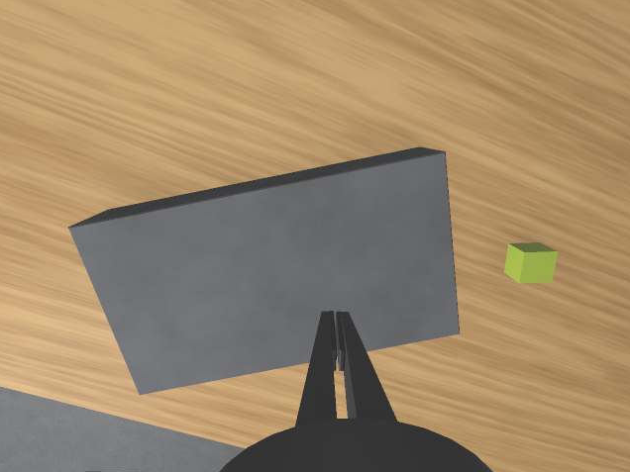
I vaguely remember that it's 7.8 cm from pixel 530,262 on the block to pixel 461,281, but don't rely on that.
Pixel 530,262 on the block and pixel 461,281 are 5.3 cm apart.
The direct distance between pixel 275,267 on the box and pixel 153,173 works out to 11.9 cm.
